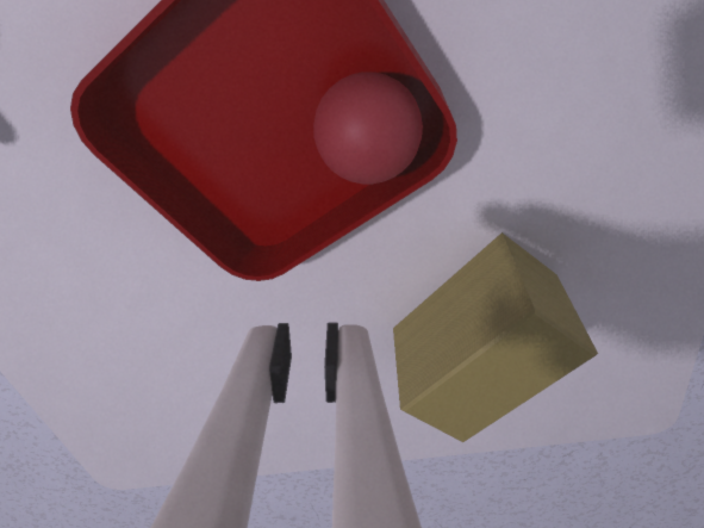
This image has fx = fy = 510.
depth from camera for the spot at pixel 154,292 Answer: Depth: 11.2 in.
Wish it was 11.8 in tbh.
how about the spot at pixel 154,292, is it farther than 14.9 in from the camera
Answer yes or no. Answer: No
